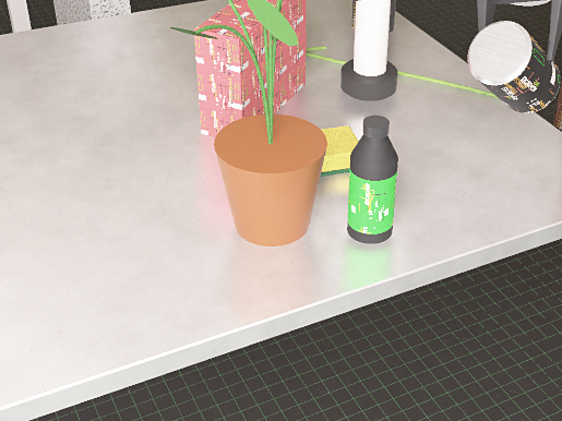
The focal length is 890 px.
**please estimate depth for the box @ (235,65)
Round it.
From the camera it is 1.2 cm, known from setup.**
Roughly 1.18 metres. The 1.2 cm figure must have the wrong number or unit.

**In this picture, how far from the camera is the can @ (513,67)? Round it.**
0.94 metres

